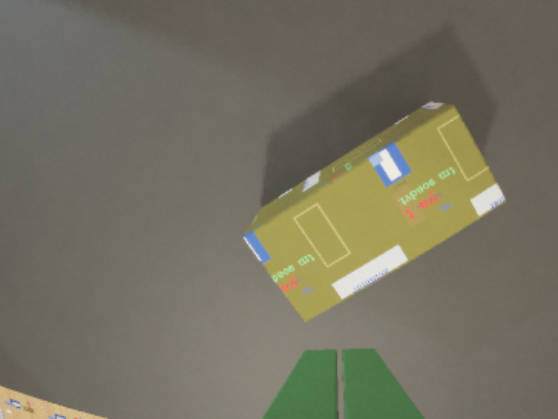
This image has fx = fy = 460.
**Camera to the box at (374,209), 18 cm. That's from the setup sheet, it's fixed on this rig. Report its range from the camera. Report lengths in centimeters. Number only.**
18

